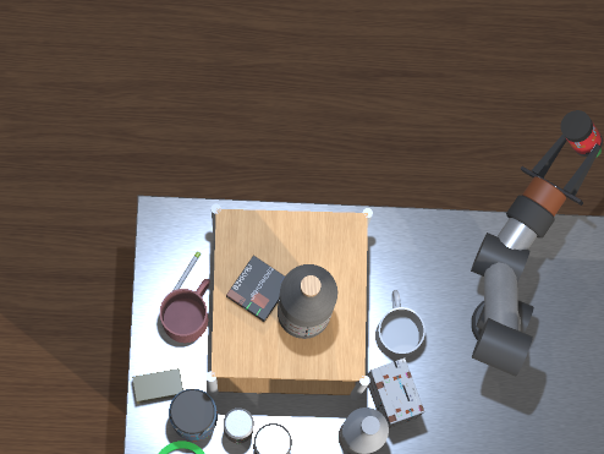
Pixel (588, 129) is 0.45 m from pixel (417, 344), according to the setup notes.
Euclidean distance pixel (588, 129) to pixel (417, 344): 0.45 m.
